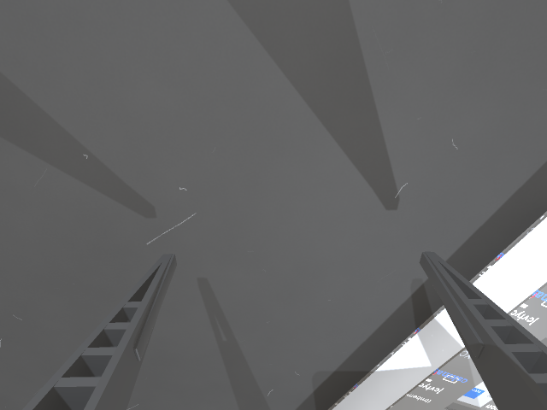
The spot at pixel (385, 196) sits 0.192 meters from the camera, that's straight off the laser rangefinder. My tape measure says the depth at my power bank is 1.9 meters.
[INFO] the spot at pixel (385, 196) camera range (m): 0.192
